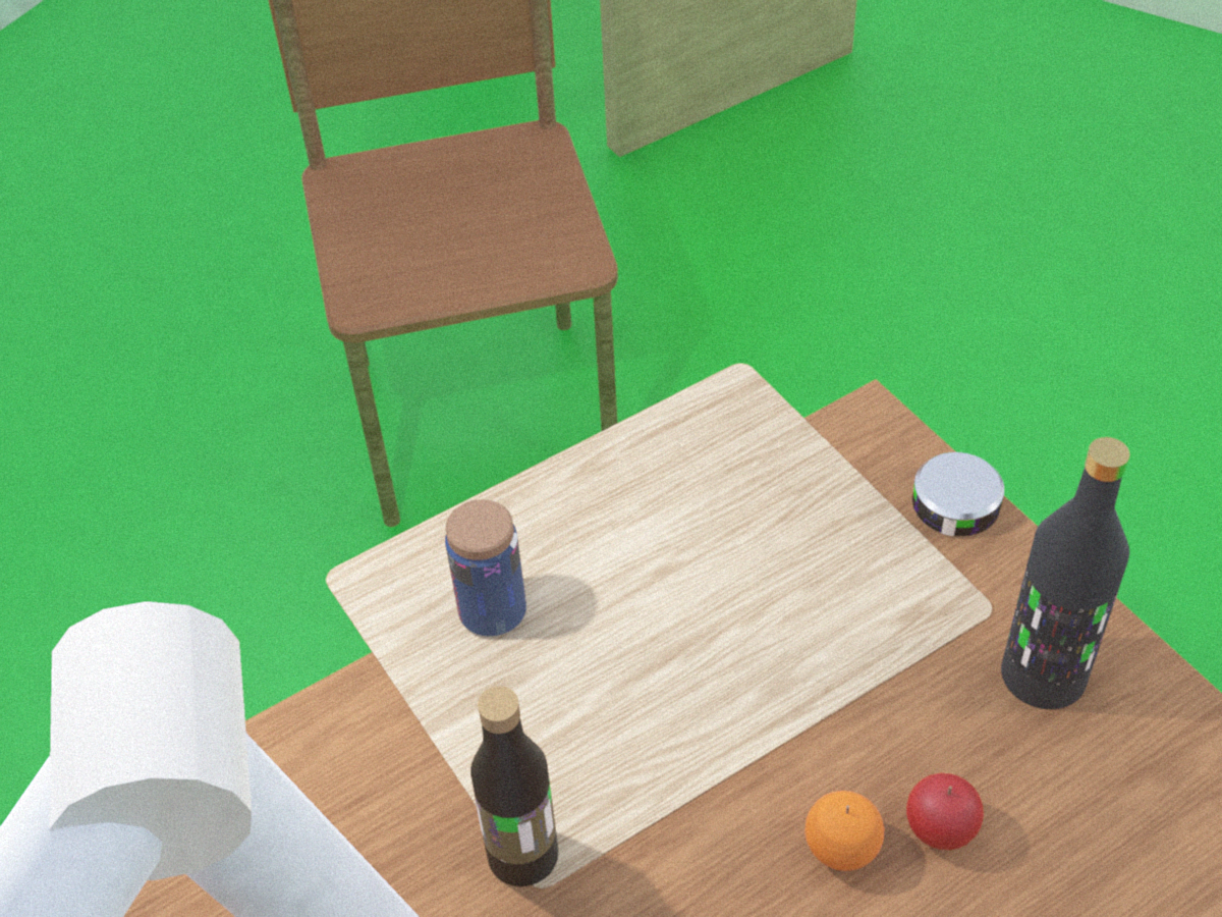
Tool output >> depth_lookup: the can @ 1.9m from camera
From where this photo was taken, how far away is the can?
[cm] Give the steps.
Distance from the camera ~ 190.0 cm (as stated)
No estimate is needed, so the answer is 190.0 cm.
